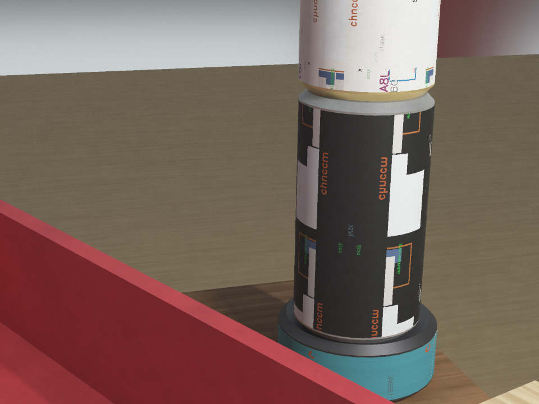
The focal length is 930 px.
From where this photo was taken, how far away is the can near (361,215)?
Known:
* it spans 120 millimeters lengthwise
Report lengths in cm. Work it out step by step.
True span ≈ 12.0 cm (your figure)
Edge pixels: (359, 343), (366, 101)
Apparent span = √((366 - 359)² + (343 - 101)²) = 242 px
Depth = focal length · true span / apparent span = 930 · 12.0 / 242 = 46.1 cm
